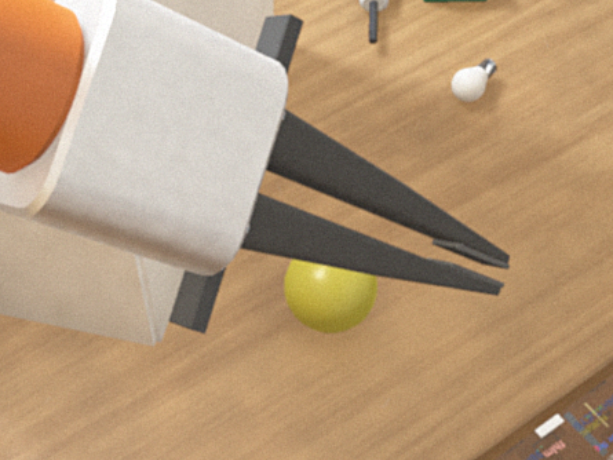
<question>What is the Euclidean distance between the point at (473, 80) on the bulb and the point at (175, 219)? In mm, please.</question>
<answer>Roughly 585 mm.</answer>
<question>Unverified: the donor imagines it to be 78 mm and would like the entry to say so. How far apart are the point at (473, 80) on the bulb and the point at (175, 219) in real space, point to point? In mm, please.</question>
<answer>About 585 mm apart.</answer>
